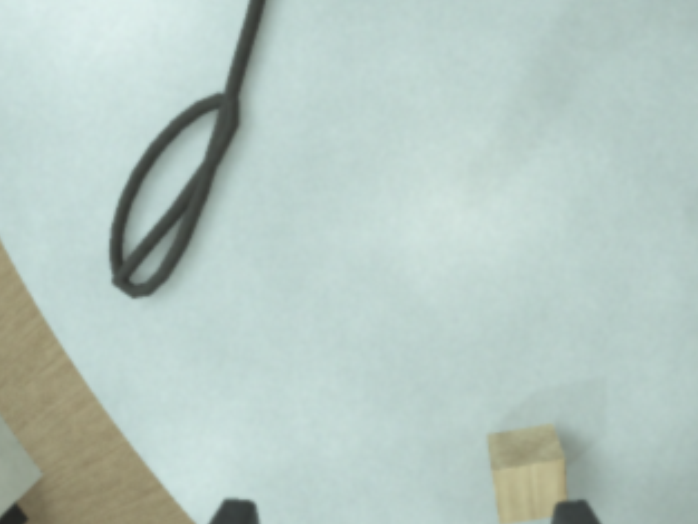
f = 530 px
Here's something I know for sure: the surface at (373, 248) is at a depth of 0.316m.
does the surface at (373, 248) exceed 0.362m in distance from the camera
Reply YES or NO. NO
